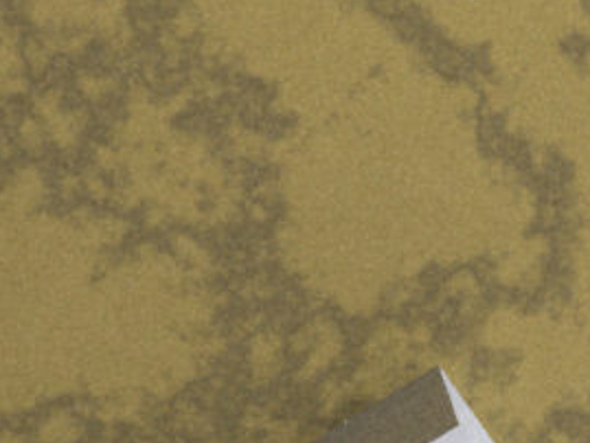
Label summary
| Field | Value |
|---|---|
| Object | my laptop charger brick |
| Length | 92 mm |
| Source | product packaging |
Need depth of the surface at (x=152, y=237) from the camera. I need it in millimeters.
The depth is 213 mm.
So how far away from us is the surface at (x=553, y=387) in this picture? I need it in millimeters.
About 225 mm.
